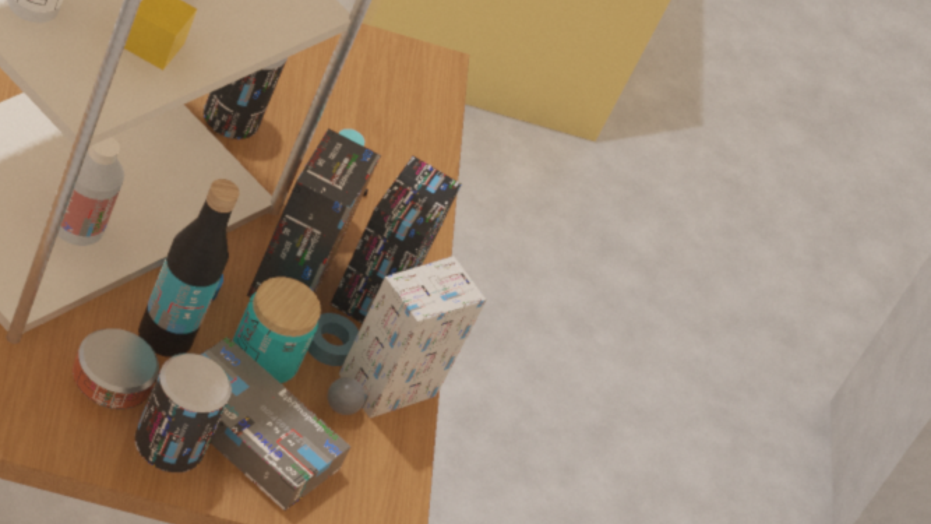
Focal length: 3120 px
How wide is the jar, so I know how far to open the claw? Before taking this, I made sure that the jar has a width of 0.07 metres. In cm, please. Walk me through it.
Physical size: about 7.0 cm, as given
There's nothing to calculate: the width is 7.0 cm.
